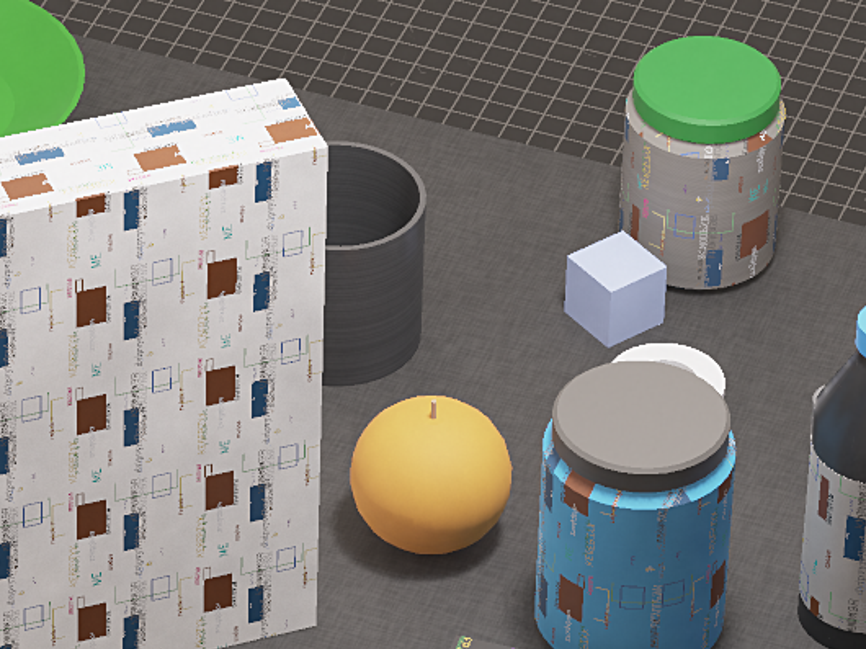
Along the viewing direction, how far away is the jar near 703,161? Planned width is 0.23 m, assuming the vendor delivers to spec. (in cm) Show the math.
True size: about 7.8 cm
Endpoints: (623, 157), (779, 169)
Apparent size = sqrt((779 - 623)^2 + (169 - 157)^2) = 156 px
Focal length: about 7230 px
Distance from the camera = focal length * true size / apparent size = 7230 * 7.8 / 156 = 361.5 cm
